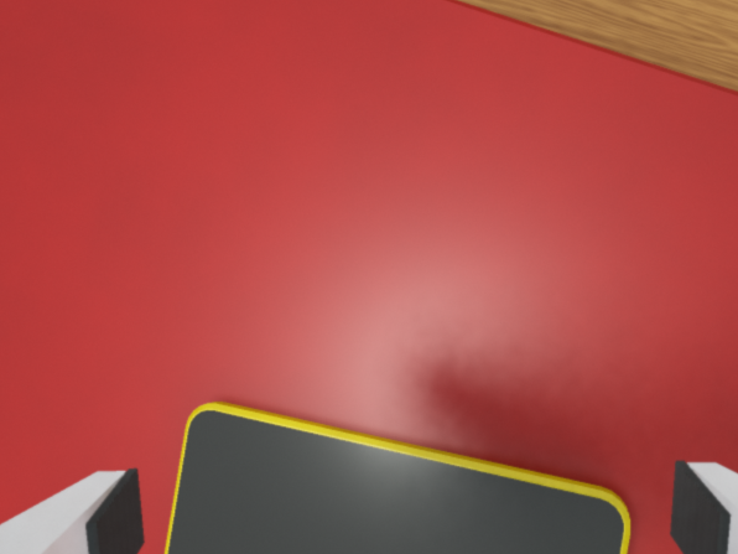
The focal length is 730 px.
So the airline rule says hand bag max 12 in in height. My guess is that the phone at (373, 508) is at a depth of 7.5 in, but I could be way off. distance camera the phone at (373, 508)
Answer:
Approximately 9.1 in.
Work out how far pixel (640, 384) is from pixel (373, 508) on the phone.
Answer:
Approximately 3.6 in.
